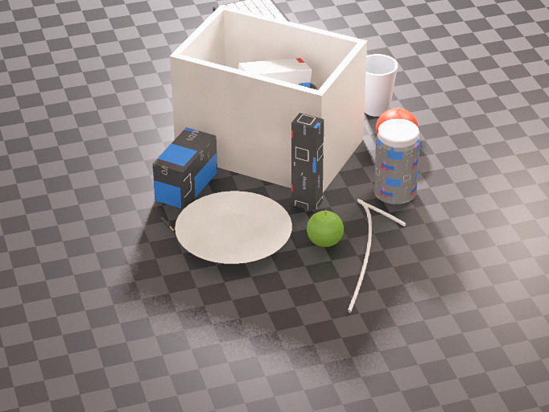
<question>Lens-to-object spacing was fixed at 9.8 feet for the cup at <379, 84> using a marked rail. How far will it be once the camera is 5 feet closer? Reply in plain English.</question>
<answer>That would be 4.8 feet.</answer>
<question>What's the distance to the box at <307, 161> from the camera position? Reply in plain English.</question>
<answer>Measured from the camera, the box at <307, 161> is 9 feet away.</answer>
